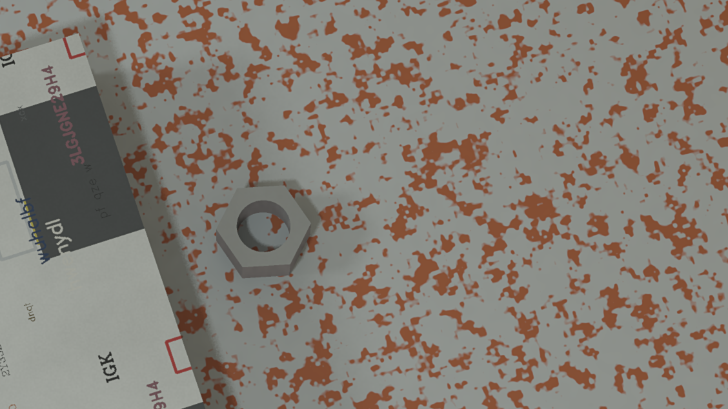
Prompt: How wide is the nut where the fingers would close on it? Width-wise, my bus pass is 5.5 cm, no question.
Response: 2.9 cm.

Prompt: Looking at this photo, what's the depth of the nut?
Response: 103.1 cm.

